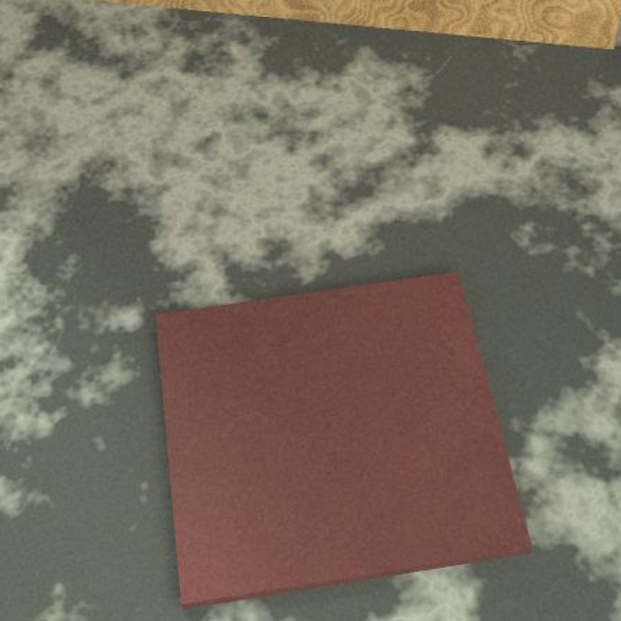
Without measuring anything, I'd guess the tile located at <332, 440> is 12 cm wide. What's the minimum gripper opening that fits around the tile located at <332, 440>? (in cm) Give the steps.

Depth: about 27.1 cm
Edge pixels: (168, 462), (494, 410)
Span in the image = sqrt((494 - 168)^2 + (462 - 410)^2) = 330 px
Focal length: about 1200 px
True span = depth * span in the image / focal length = 27.1 * 330 / 1200 = 7.5 cm
